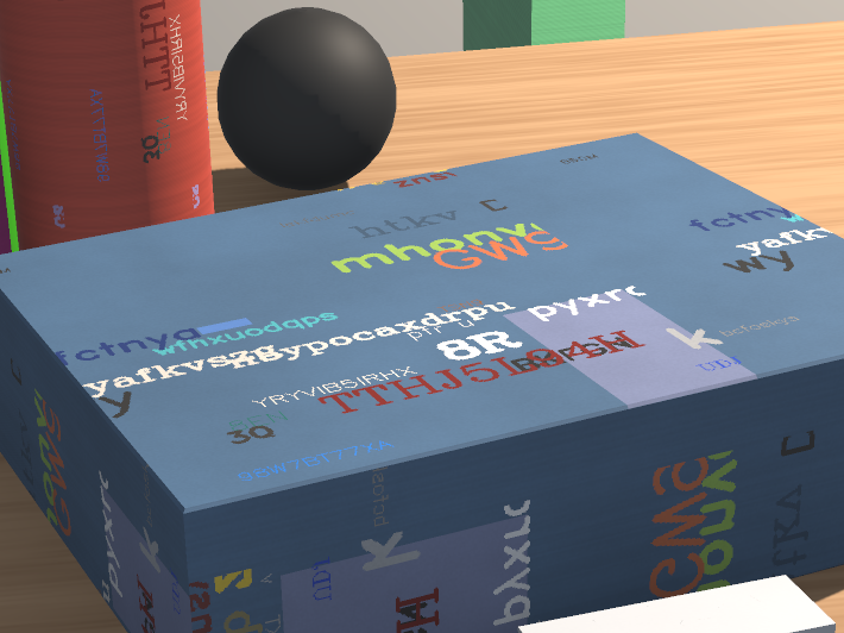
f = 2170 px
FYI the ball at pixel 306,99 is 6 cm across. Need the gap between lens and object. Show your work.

True span: about 6.0 cm, as given
Opposite edges: (242, 163), (370, 35)
Span in the image = sqrt((370 - 242)^2 + (163 - 35)^2) = 181 px
Depth = focal length * true span / span in the image = 2170 * 6.0 / 181 = 71.9 cm
